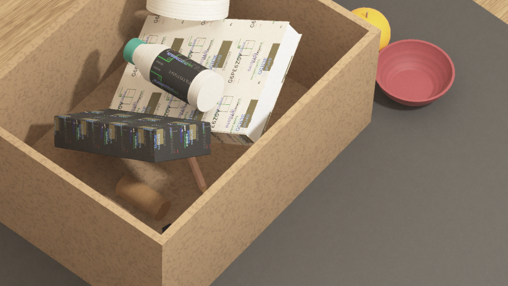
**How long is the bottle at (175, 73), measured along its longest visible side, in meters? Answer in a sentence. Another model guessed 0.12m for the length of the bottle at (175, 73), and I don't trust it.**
The overall length of the bottle at (175, 73) works out to 0.13m.

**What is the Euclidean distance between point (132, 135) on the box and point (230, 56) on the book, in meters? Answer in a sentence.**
In the real scene, point (132, 135) on the box and point (230, 56) on the book are separated by 0.17m, point to point.

